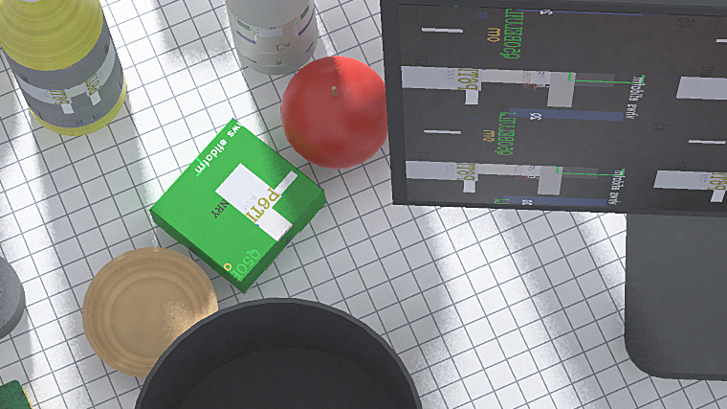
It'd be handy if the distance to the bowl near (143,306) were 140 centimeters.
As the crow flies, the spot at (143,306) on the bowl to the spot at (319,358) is 11 centimeters.
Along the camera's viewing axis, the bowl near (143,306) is 153 centimeters out.
